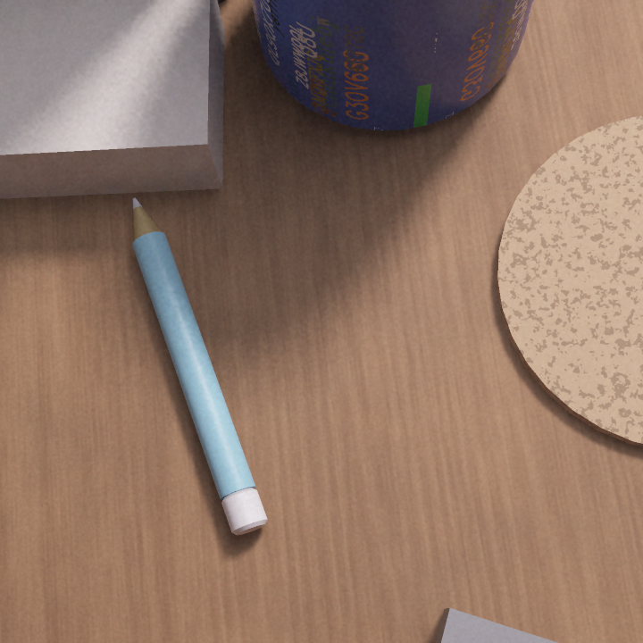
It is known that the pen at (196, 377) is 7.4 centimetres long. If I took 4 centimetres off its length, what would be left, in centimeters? That would be 3.4 centimetres.
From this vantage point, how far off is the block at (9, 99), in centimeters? Depth: 20.9 centimetres.
